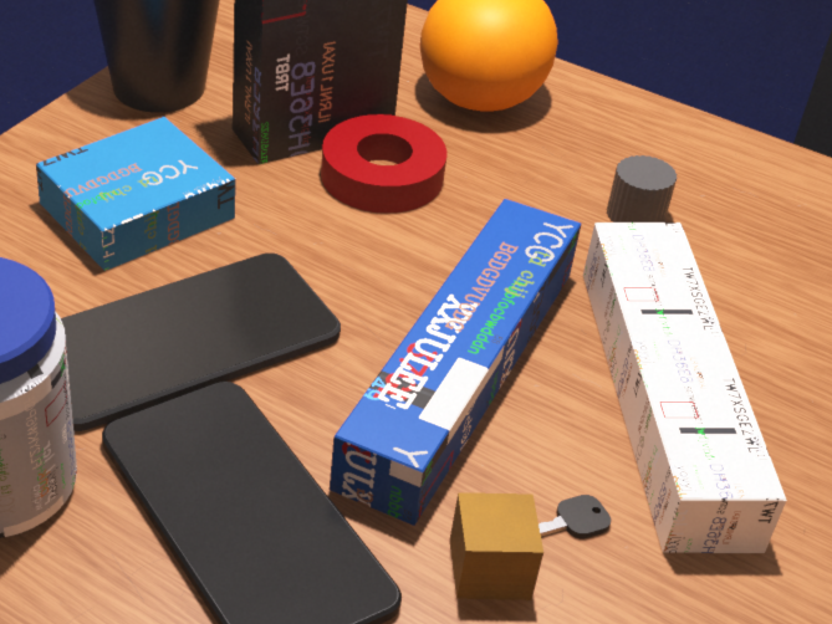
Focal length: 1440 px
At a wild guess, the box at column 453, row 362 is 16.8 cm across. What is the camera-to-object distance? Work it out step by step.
True size: about 5.0 cm
Opposite edges: (412, 329), (500, 385)
Size in pixels = sqrt((500 - 412)^2 + (385 - 329)^2) = 104 px
Distance from the camera = focal length * true size / size in pixels = 1440 * 5.0 / 104 = 69.2 cm
